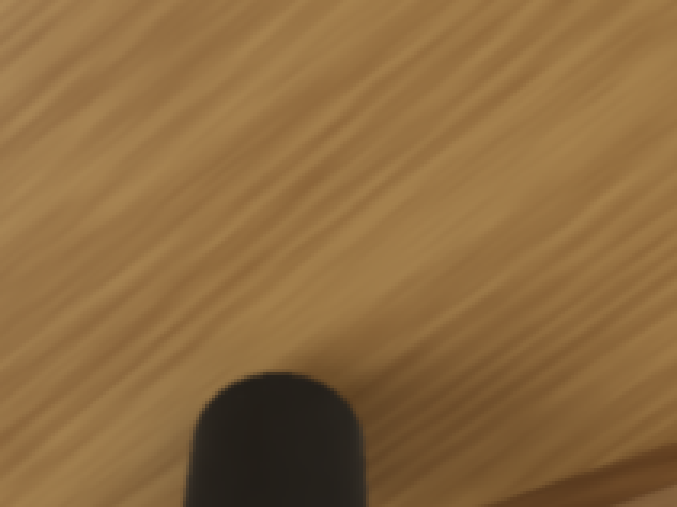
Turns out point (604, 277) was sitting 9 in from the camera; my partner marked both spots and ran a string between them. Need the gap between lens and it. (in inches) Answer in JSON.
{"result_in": 9}
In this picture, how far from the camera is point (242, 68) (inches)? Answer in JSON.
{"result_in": 8.4}
